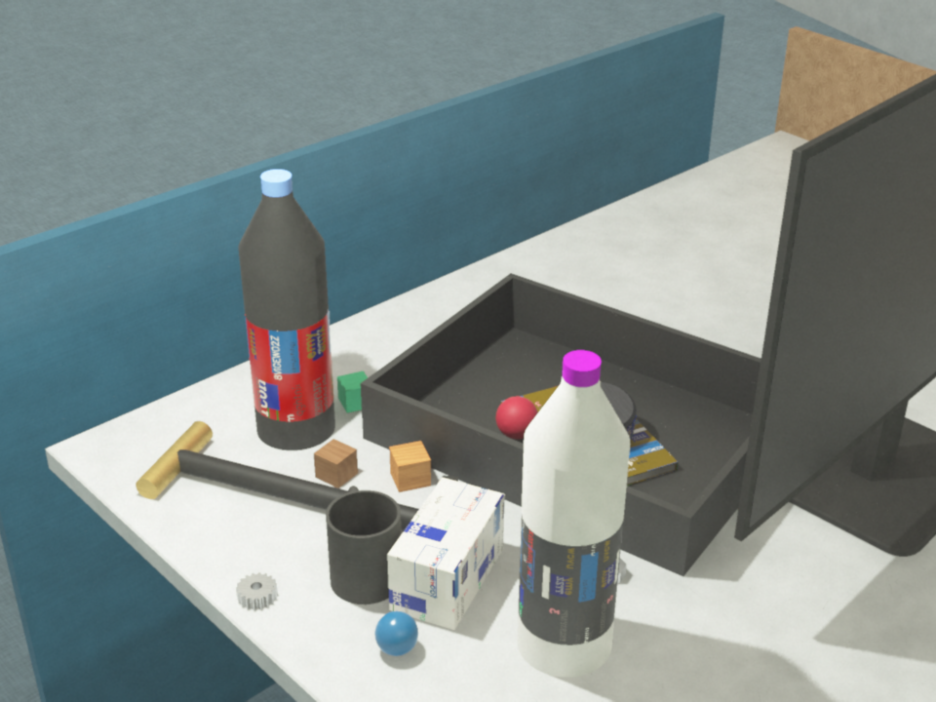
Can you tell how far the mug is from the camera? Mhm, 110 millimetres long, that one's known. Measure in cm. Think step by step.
Actual span = 11.0 cm, as given
Edges: (363, 489), (363, 604)
Span in pixels = 604 − 489 = 115 px
Focal length ≈ 1320 px
Distance from the camera = focal length × actual span ÷ span in pixels = 1320 × 11.0 ÷ 115 = 126.3 cm
